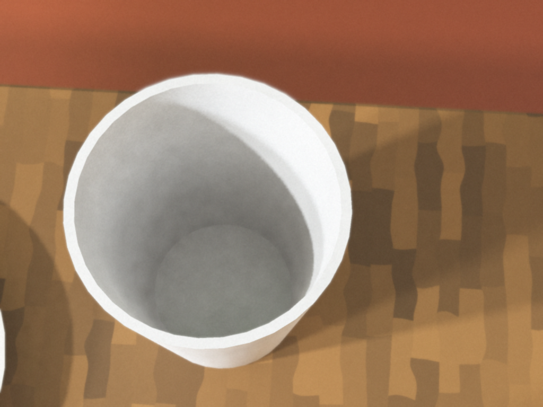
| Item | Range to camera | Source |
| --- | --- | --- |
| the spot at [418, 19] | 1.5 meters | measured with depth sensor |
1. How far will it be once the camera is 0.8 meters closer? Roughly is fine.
Going by the figure you gave, it's 0.7 meters.
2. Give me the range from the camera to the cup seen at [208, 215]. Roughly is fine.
0.53 meters.
